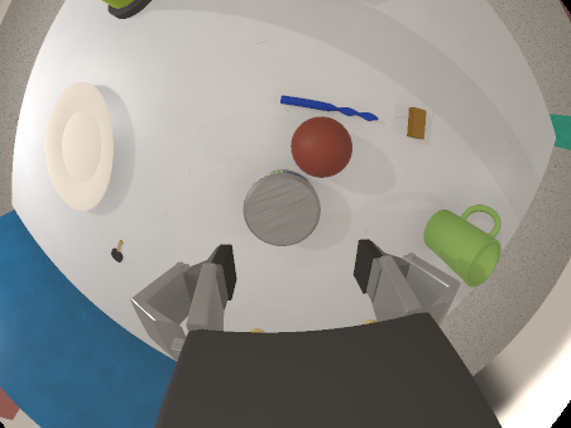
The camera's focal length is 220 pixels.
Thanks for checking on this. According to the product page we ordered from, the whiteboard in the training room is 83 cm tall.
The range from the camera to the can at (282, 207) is 23.1 cm.
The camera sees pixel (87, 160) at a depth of 23.6 cm.
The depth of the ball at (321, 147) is 18.3 cm.
